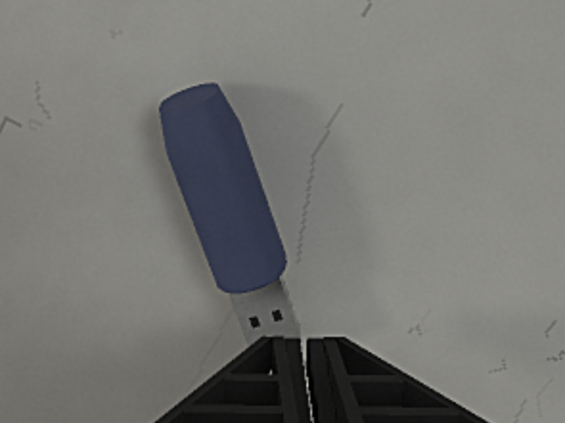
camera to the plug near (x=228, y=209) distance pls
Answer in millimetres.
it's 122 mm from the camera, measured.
122 mm.
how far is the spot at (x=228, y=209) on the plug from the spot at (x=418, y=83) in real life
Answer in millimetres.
31 mm.
